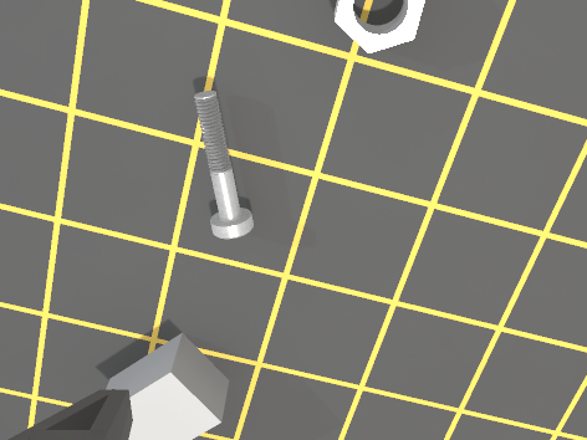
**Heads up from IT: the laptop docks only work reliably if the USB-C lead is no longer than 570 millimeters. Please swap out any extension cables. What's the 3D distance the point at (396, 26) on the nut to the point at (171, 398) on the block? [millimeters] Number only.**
161

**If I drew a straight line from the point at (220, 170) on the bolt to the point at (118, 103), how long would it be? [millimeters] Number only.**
43

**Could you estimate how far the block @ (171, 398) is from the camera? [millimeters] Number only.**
284

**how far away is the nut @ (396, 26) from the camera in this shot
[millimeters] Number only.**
232

